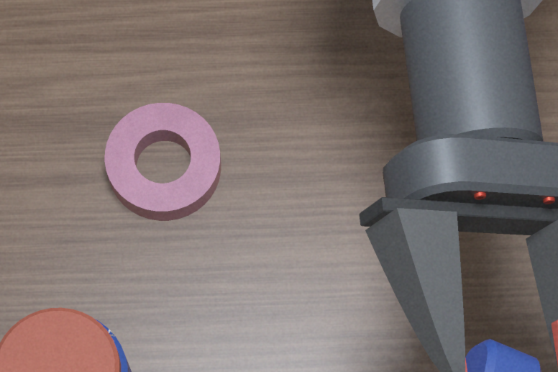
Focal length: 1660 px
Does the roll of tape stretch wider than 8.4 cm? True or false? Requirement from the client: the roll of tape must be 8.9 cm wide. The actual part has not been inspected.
False
